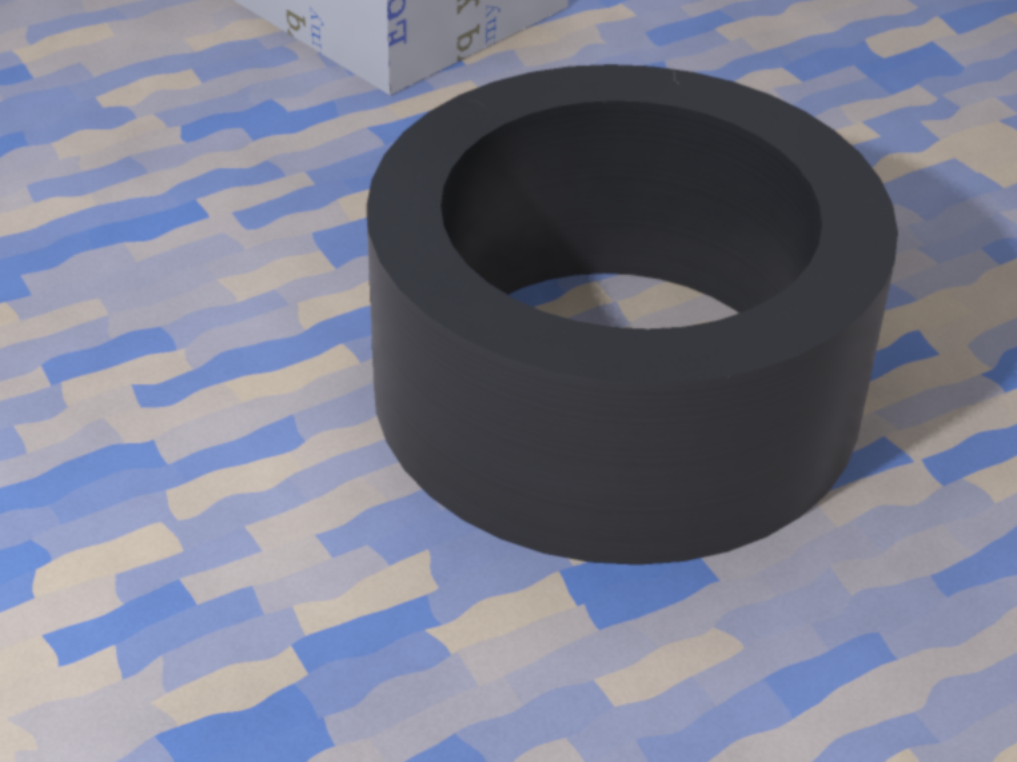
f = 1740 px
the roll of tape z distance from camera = 0.312 metres
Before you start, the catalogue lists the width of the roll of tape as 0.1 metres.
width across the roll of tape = 0.1 metres
